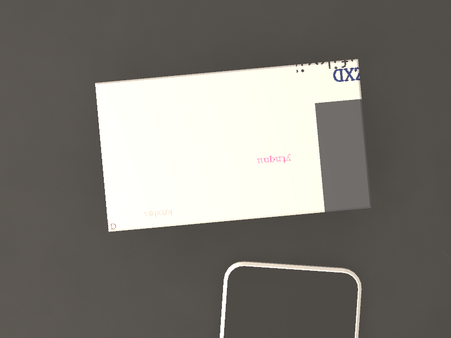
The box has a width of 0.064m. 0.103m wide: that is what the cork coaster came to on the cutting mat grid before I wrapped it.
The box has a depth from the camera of 0.42m.
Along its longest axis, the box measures 0.112m.
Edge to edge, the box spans 0.064m.
